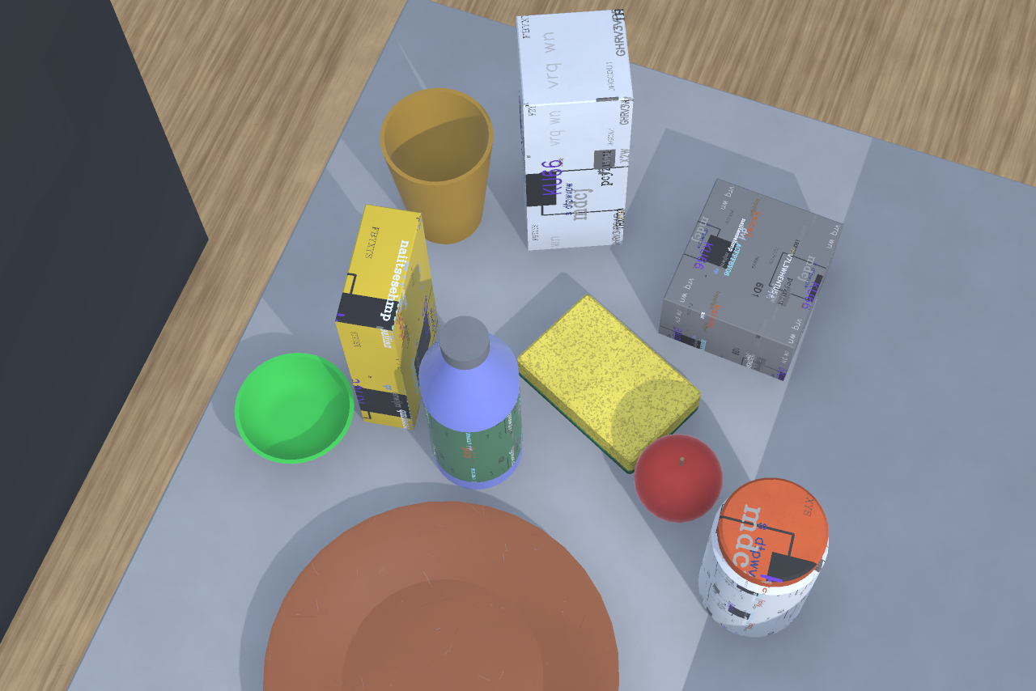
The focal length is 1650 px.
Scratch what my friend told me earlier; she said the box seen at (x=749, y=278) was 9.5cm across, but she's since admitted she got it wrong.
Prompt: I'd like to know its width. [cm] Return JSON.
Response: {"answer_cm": 9.6}

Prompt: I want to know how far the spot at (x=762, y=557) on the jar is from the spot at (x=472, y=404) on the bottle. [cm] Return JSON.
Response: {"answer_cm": 19.9}

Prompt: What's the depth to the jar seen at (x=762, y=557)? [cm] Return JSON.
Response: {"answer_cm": 98.9}

